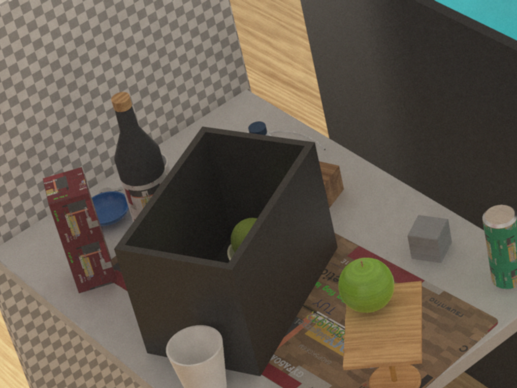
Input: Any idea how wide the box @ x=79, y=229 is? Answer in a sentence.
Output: It's about 0.07 m across.
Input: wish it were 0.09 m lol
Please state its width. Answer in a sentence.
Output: It's about 0.07 m across.
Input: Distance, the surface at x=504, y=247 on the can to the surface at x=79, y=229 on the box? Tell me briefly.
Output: Around 0.68 m, point to point.
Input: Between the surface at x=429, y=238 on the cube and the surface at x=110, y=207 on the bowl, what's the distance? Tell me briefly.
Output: Straight line: 0.6 m.
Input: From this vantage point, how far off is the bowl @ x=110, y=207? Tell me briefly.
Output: Approximately 3.18 m.
